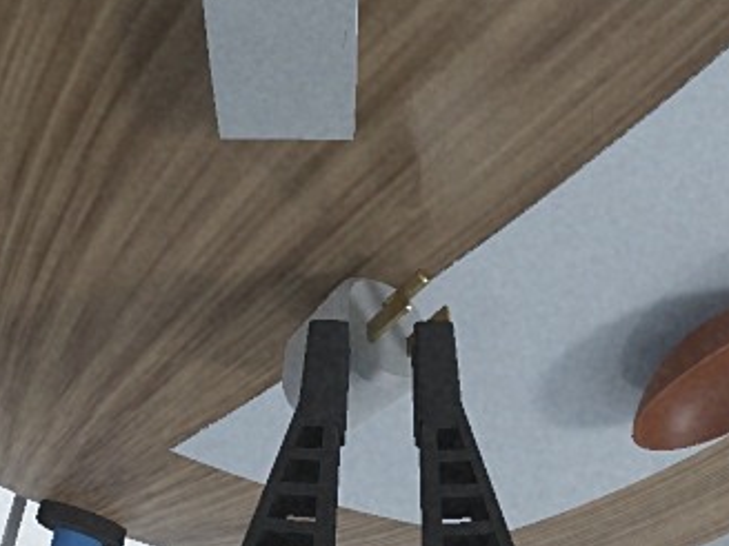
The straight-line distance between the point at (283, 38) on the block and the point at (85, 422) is 247mm.
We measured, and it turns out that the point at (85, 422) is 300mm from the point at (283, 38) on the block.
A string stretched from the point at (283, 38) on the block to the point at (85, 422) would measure 300mm.
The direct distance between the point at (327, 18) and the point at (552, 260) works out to 125mm.
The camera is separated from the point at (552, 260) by 181mm.
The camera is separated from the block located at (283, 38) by 97mm.
